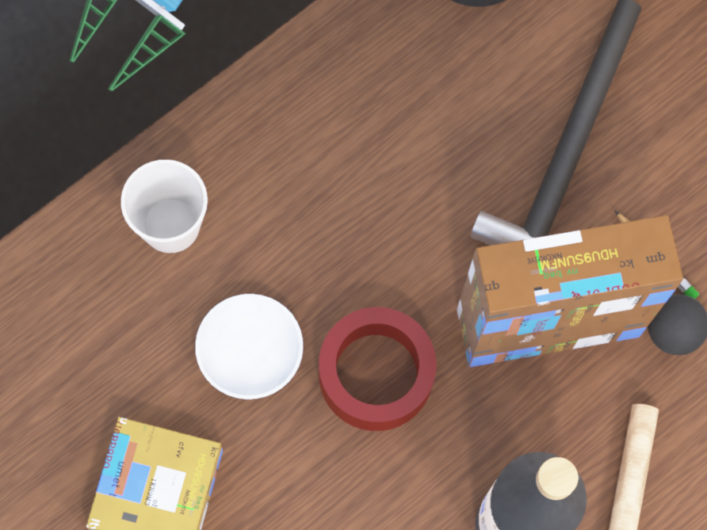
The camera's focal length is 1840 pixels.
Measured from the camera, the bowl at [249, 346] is 1.72 m away.
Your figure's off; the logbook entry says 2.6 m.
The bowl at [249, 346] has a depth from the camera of 2.6 m.
